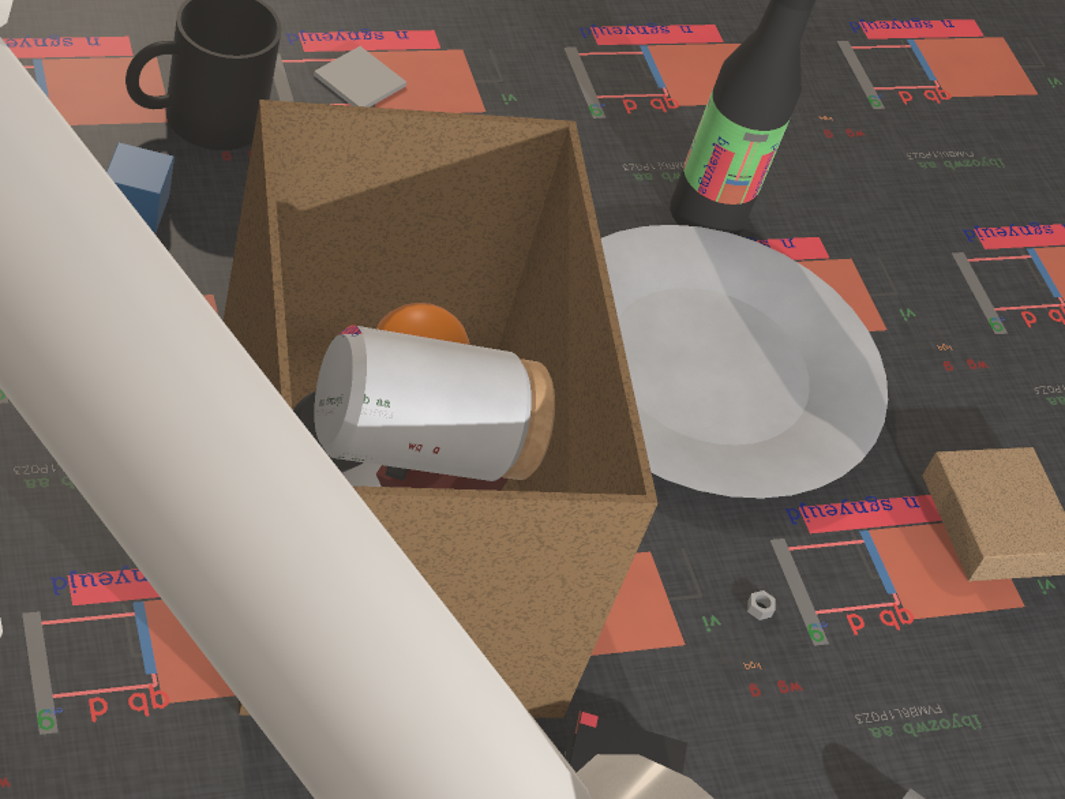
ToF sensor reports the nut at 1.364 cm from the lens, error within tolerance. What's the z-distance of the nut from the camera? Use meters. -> That 1.364 cm doesn't fit this picture. I'd estimate 1.364 m.
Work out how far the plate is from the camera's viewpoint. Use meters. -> 1.501 m
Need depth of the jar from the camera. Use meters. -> 1.154 m
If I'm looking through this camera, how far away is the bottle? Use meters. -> 1.491 m
